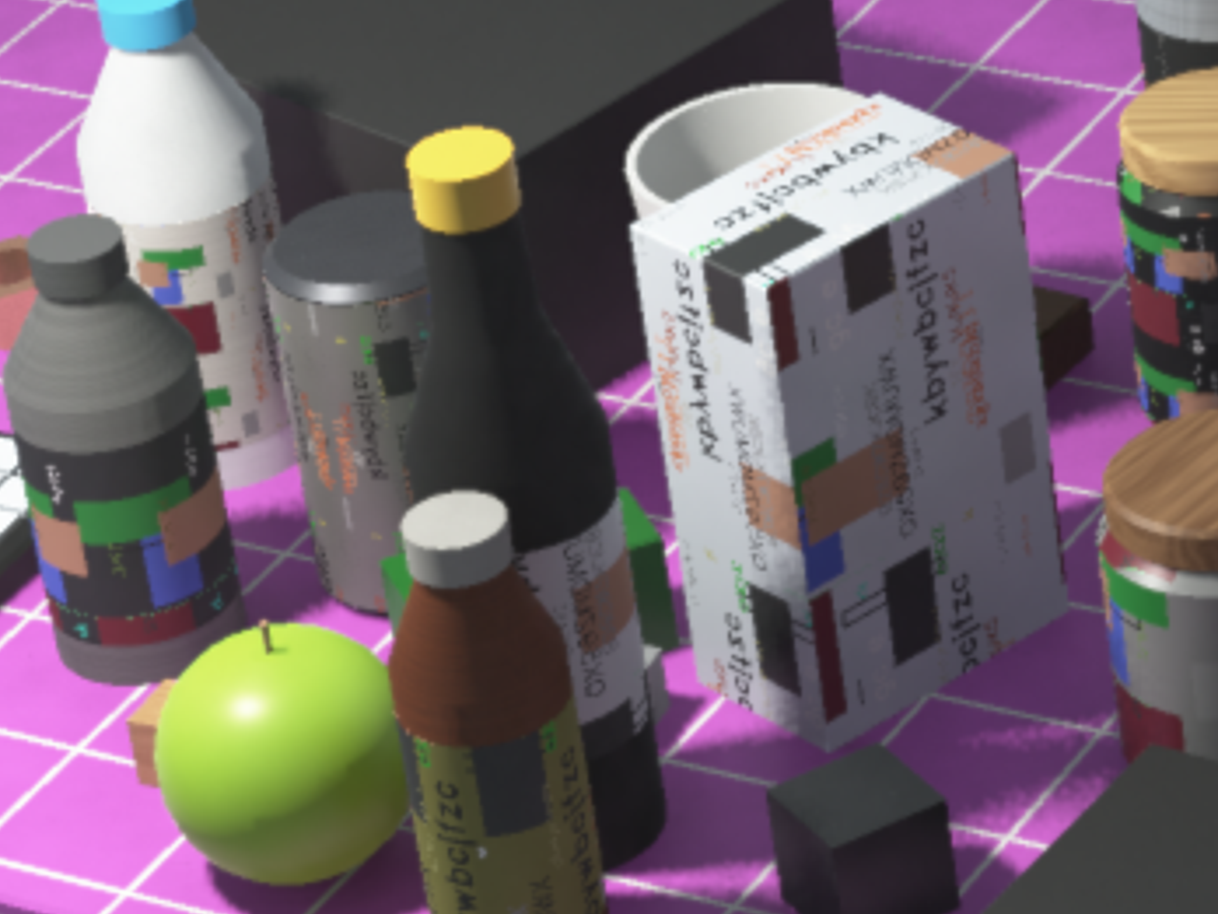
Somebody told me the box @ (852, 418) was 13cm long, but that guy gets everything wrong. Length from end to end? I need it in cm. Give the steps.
Distance from the camera ≈ 213.0 cm
Endpoints: (814, 130), (900, 708)
Size in the image = √((900 − 814)² + (708 − 130)²) = 584 px
Focal length ≈ 7060 px
True size = distance from the camera × size in the image / focal length = 213.0 × 584 / 7060 = 17.6 cm
